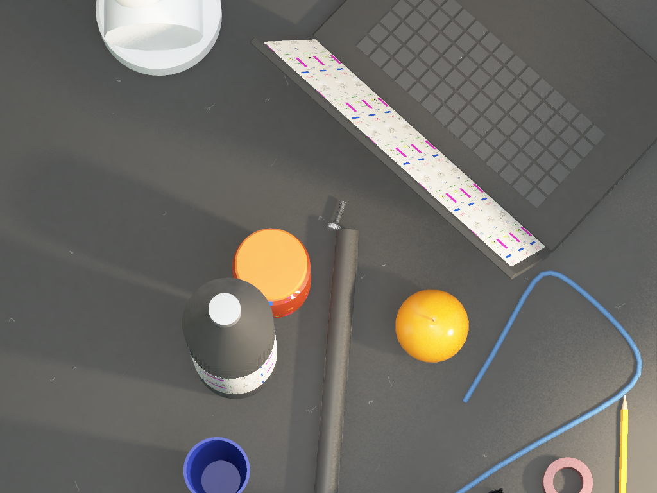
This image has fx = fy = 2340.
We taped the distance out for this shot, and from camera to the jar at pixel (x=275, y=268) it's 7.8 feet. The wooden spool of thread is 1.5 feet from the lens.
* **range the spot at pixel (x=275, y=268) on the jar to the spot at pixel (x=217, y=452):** 0.7 feet
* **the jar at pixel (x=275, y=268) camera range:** 7.8 feet
